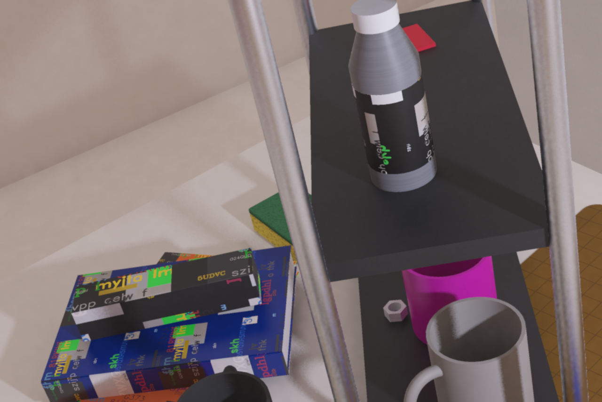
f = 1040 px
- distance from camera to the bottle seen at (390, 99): 676 millimeters.
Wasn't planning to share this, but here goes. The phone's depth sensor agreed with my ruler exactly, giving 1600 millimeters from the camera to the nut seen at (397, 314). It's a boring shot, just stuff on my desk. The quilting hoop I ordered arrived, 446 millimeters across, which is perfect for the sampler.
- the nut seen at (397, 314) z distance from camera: 1600 millimeters.
